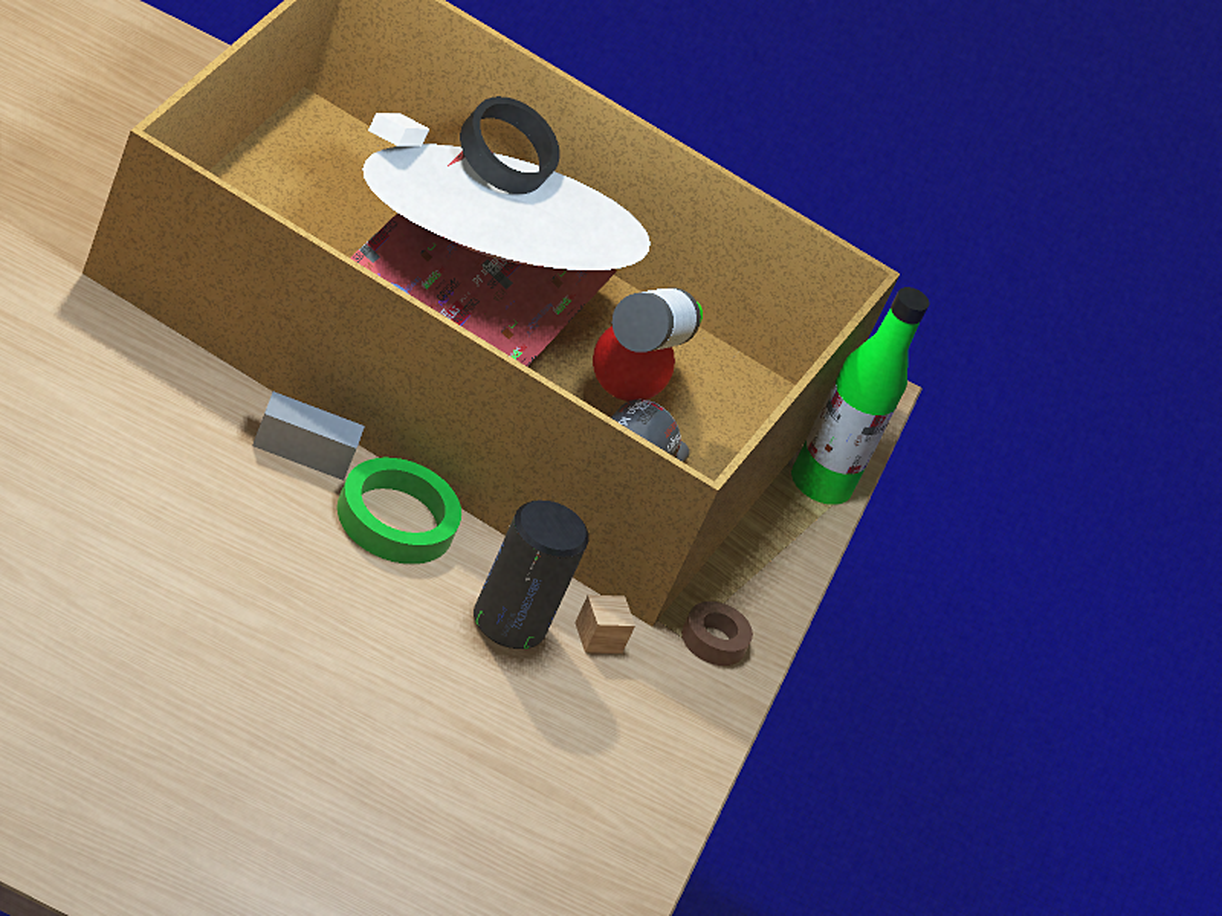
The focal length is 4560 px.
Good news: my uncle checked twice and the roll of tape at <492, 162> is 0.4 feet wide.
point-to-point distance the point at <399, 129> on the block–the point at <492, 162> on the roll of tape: 0.4 feet
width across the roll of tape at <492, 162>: 0.4 feet
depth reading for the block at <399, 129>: 18.1 feet
